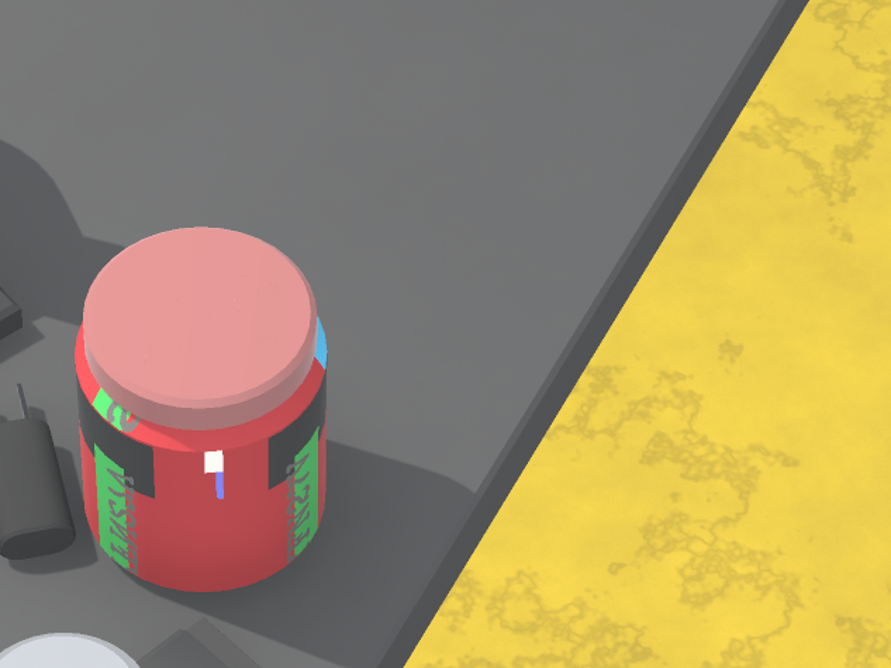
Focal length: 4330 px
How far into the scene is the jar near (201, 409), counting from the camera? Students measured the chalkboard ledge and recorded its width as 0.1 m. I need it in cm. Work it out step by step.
Actual span ≈ 12.0 cm
Endpoints: (200, 227), (200, 591)
Span in the image = 591 - 227 = 364 px
Distance from the camera = focal length × actual span / span in the image = 4330 × 12.0 / 364 = 142.7 cm
